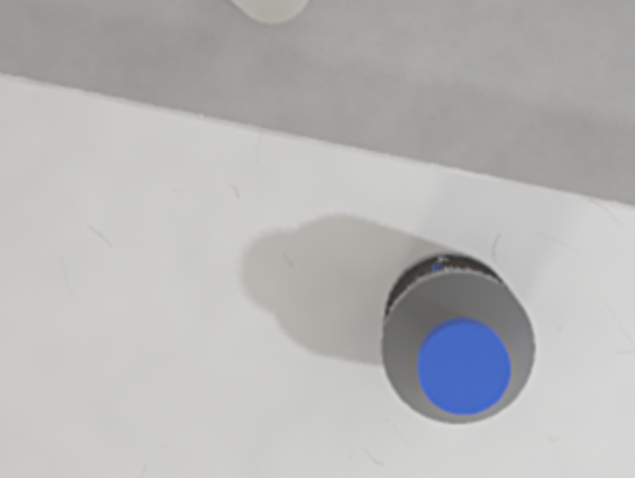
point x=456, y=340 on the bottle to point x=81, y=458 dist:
209 mm
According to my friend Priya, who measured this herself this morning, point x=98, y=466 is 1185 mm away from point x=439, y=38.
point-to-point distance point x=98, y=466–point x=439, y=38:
1185 mm
